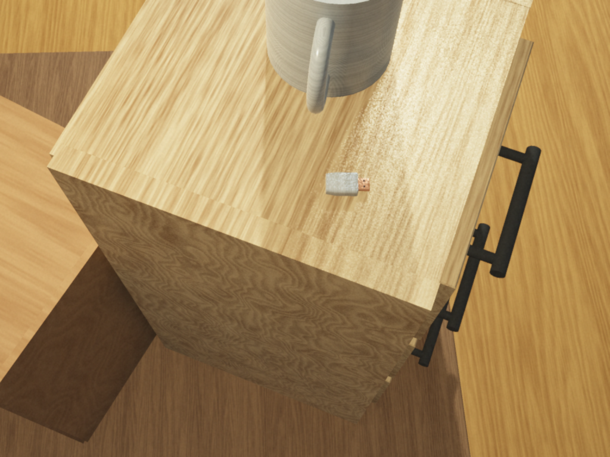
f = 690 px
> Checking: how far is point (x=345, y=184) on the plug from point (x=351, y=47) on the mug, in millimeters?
About 77 mm
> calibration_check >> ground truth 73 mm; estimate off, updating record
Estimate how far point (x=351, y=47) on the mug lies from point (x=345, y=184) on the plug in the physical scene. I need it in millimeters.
73 mm
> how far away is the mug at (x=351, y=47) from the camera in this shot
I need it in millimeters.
About 365 mm
